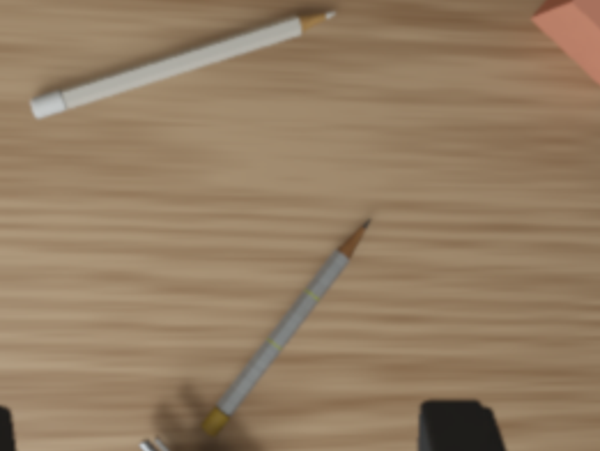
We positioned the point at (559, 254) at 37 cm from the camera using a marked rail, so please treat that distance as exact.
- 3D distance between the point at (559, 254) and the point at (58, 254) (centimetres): 18
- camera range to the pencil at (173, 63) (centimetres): 34
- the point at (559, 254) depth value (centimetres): 37
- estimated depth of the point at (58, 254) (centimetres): 34
